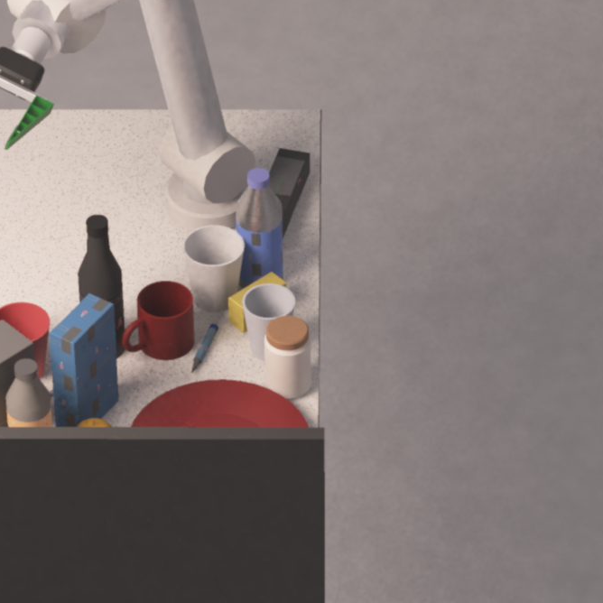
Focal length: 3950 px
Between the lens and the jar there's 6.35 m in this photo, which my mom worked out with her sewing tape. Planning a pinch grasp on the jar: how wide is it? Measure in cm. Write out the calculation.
Depth ~ 635.0 cm (your figure)
Edges: (264, 357), (310, 357)
Span in pixels = 310 - 264 = 46 px
Physical span = depth * span in pixels / focal length = 635.0 * 46 / 3950 = 7.4 cm
